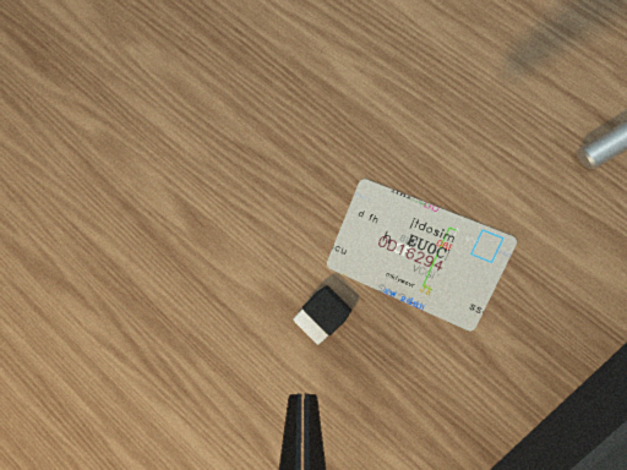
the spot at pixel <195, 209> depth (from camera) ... 246mm
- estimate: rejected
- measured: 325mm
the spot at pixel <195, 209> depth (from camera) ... 325mm
